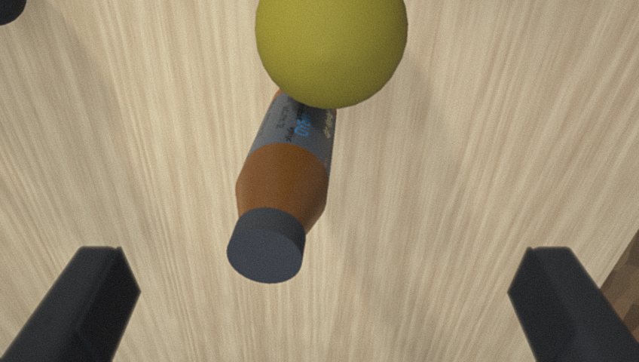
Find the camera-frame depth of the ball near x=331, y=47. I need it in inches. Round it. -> 7 inches
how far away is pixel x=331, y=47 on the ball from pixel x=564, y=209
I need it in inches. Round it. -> 9 inches
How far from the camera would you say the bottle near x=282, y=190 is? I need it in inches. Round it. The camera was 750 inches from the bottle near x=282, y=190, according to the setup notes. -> About 7 inches, going by the photo. Is 750 inches a typo?
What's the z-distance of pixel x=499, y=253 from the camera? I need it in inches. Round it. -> 13 inches
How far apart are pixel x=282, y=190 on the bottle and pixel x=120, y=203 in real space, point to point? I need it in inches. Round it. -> 8 inches
